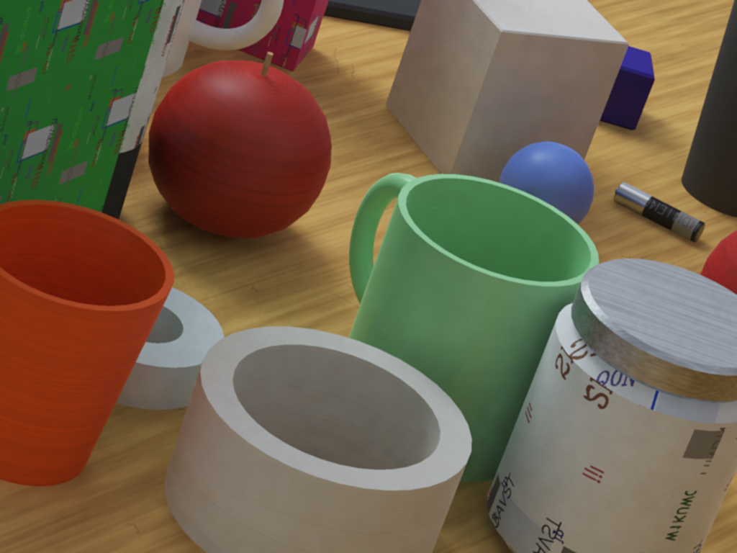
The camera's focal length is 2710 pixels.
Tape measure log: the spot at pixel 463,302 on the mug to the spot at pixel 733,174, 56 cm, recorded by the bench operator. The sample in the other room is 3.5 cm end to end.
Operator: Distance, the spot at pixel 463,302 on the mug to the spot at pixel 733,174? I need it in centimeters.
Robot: 56
